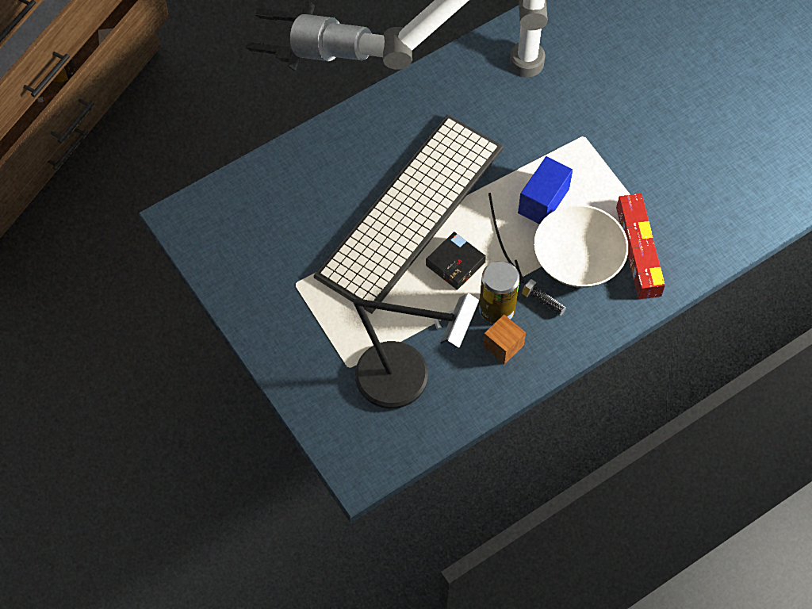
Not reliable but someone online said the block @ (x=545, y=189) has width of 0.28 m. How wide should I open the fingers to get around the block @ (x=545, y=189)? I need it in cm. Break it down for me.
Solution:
Depth ≈ 280.4 cm
Edges: (529, 180), (560, 201)
Size in pixels = √((560 - 529)² + (201 - 180)²) = 37 px
Focal length ≈ 1530 px
Real size = depth × size in pixels / focal length = 280.4 × 37 / 1530 = 6.8 cm
